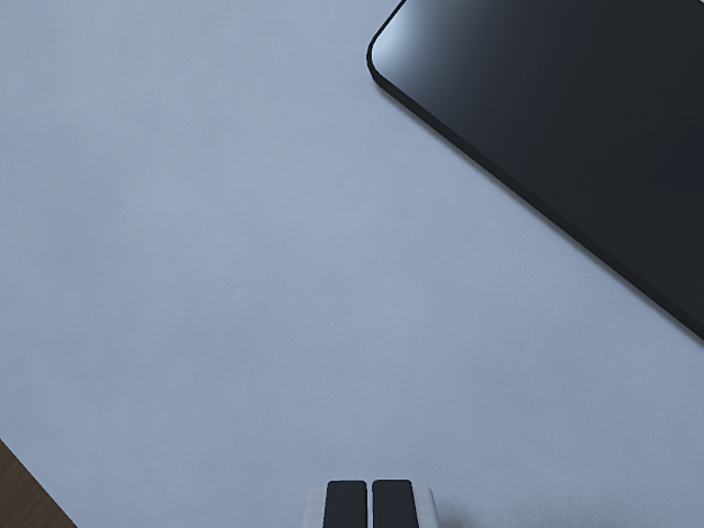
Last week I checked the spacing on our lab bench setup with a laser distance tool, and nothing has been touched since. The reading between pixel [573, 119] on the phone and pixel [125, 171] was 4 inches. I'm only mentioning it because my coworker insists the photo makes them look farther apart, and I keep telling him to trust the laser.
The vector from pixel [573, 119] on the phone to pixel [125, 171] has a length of 4 inches.
